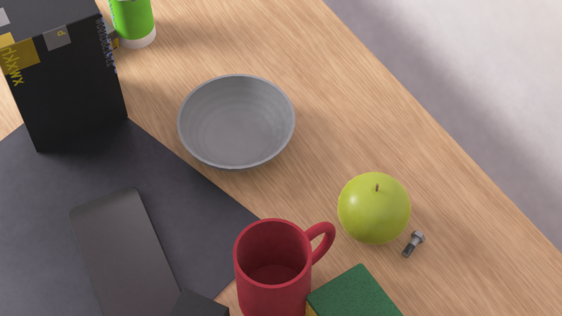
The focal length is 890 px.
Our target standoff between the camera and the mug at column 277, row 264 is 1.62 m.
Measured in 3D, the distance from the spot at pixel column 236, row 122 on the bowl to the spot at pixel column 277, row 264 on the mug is 0.17 m.
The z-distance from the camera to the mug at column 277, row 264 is 0.84 m.
